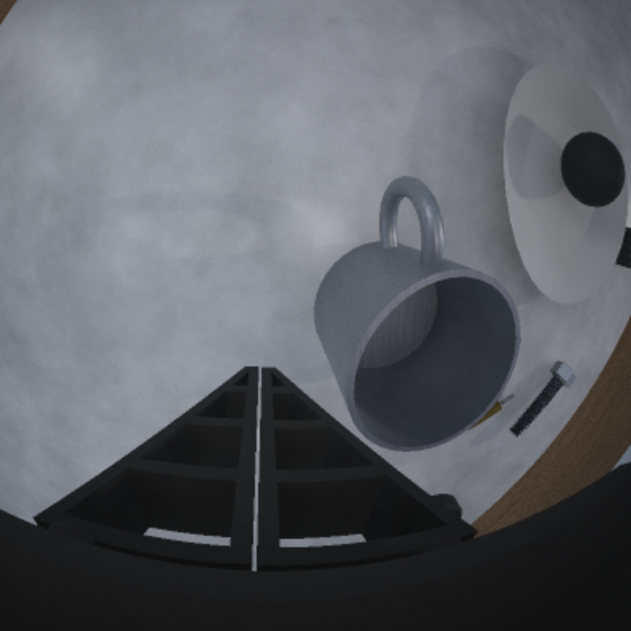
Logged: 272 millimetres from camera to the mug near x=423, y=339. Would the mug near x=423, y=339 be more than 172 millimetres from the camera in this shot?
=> yep
